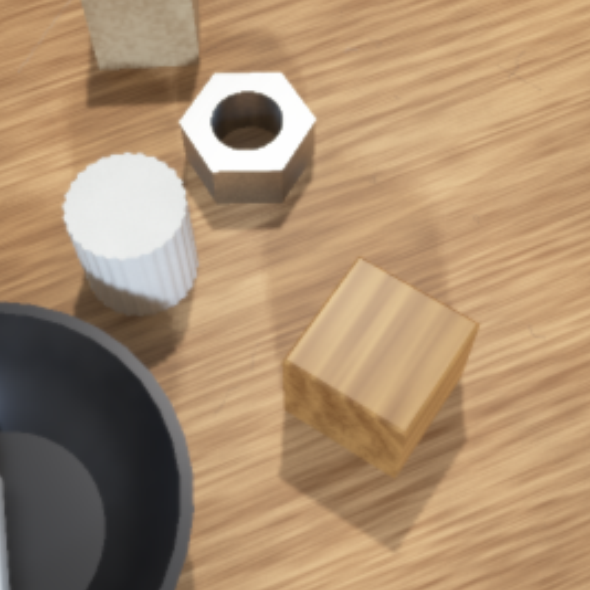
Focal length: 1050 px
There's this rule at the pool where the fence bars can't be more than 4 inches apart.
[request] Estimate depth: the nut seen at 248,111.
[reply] 12 inches
